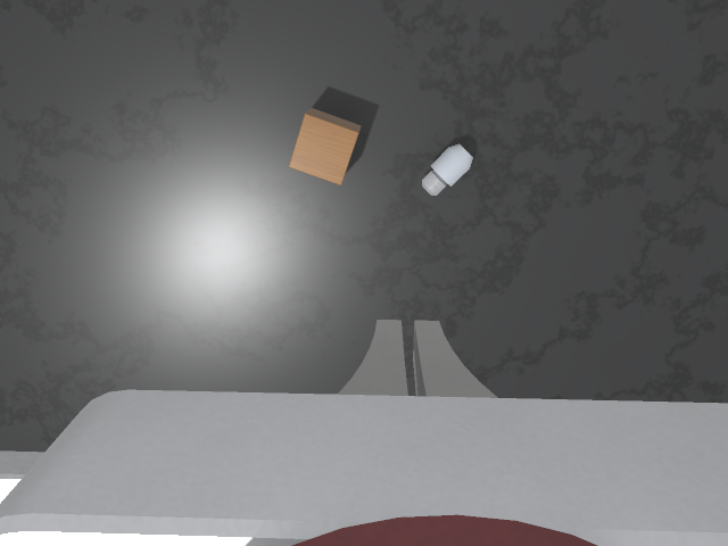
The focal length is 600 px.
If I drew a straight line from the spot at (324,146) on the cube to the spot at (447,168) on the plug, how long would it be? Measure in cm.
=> 8.6
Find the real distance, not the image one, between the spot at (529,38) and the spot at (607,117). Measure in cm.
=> 7.8
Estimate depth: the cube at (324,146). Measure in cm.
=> 39.2
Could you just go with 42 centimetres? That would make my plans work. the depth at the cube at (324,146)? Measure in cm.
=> 39.2
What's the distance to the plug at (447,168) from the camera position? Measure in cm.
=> 41.1
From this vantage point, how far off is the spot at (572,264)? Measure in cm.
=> 45.3
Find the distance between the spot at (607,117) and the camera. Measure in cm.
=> 41.5
